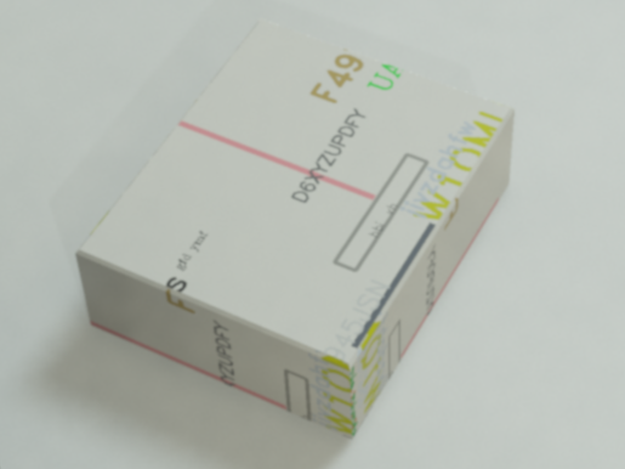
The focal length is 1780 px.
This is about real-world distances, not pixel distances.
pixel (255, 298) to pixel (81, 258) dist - 0.041 m
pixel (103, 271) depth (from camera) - 0.391 m
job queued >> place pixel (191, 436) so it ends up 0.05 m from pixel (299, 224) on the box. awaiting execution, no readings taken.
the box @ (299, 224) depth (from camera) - 0.394 m
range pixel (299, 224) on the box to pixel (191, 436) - 0.052 m
